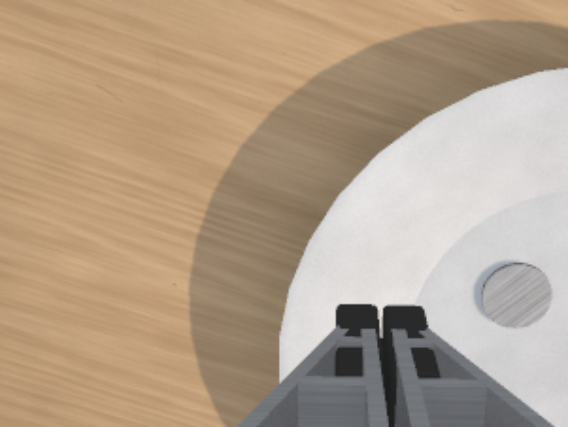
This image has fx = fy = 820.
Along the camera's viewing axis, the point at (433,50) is 268 mm out.
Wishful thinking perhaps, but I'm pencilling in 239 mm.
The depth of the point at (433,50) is 268 mm.
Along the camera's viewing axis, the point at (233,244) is 298 mm out.
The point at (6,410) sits 330 mm from the camera.
